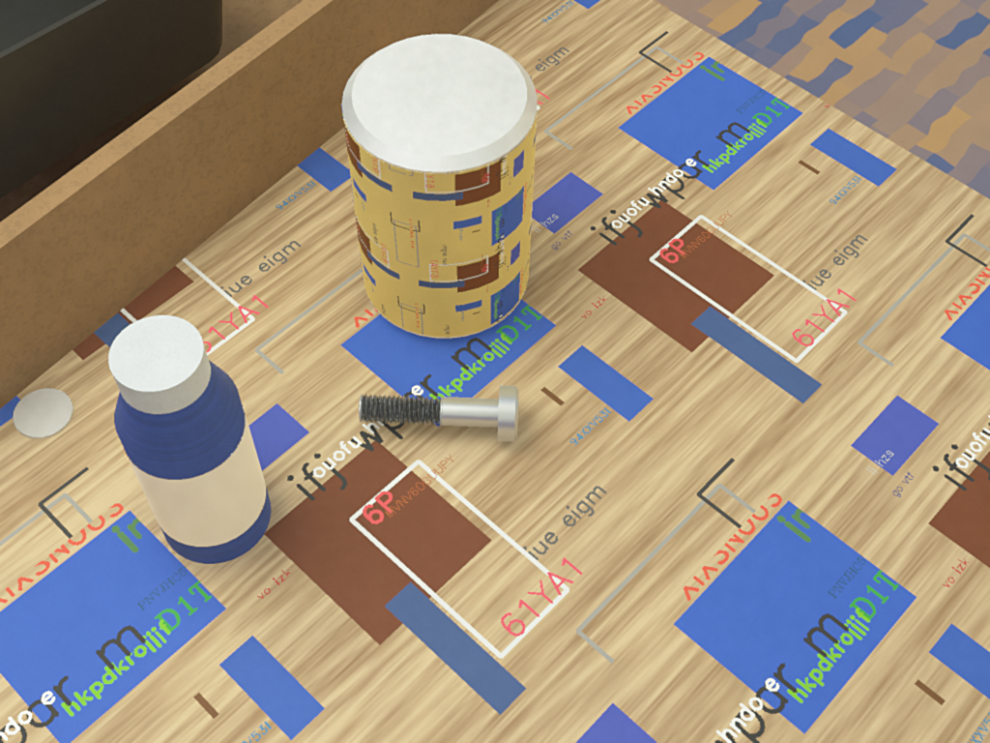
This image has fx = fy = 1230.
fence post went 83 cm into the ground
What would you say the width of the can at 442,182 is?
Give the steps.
Depth ≈ 48.0 cm
Edges: (352, 186), (533, 186)
Size in the image = 533 - 352 = 181 px
Real size = depth * size in the image / focal length = 48.0 * 181 / 1230 = 7.1 cm
